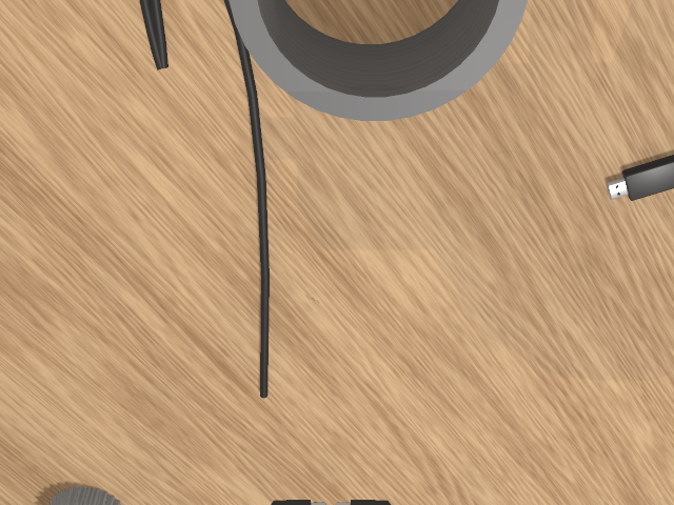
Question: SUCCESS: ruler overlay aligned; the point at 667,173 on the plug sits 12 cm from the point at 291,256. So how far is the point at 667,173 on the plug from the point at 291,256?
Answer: The answer is 12 cm.

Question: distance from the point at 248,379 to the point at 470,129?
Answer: 12.4 cm

